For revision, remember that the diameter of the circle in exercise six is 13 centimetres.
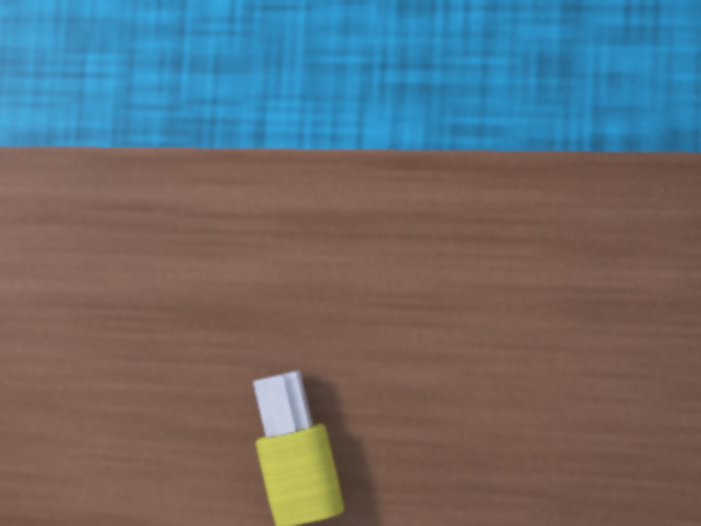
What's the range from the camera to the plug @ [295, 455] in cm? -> 24.2 centimetres.
